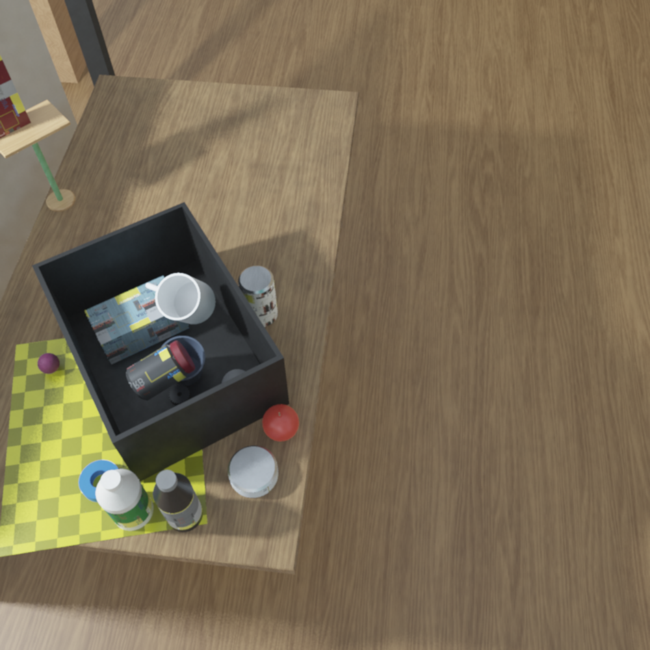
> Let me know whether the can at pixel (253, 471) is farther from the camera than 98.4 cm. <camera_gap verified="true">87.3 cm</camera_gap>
no
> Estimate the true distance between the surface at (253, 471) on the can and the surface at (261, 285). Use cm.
24.3 cm
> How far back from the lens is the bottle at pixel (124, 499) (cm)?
79.7 cm
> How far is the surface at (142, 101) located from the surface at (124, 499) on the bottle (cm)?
77 cm
